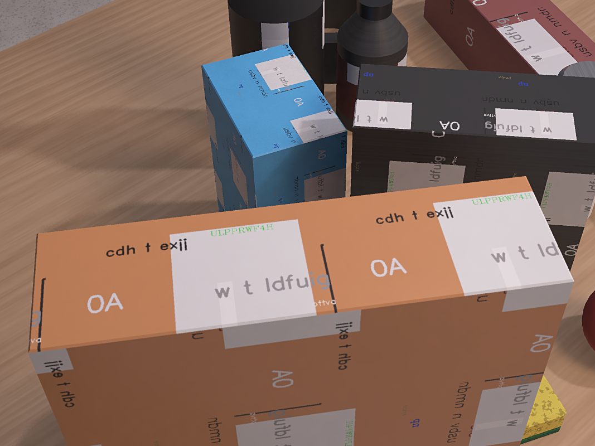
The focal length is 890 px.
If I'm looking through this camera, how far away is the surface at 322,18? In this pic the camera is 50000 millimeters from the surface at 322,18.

That 50000 millimeters doesn't fit this picture. I'd estimate 699 millimeters.

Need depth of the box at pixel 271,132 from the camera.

573 millimeters

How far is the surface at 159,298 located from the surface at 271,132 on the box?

263 millimeters

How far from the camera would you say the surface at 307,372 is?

347 millimeters

